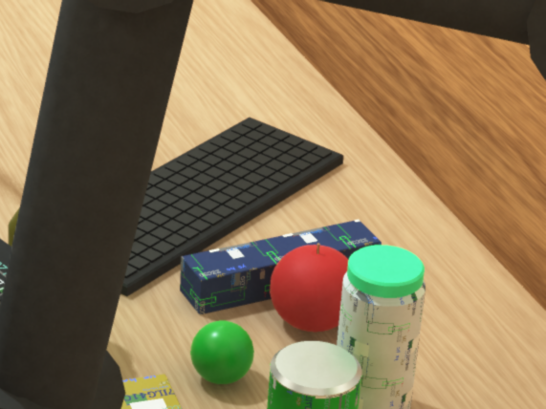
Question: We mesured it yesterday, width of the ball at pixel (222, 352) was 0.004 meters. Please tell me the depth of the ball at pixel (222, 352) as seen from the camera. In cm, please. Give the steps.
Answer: 0.004 meters can't be right, so I'll go by the picture.
Real size: about 5.6 cm
Edges: (190, 352), (253, 352)
Size in pixels = 253 - 190 = 63 px
Focal length: about 1820 px
Distance from the camera = focal length * real size / size in pixels = 1820 * 5.6 / 63 = 161.8 cm
